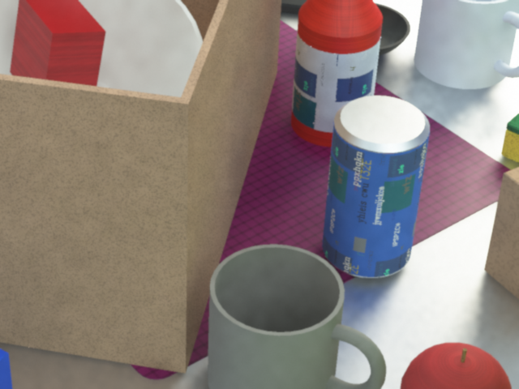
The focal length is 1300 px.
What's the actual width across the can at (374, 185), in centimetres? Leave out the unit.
6.5
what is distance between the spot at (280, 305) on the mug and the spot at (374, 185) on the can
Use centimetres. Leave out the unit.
10.5
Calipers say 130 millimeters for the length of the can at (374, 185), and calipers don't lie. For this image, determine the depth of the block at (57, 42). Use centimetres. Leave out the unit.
88.4
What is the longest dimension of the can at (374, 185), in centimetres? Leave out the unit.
13
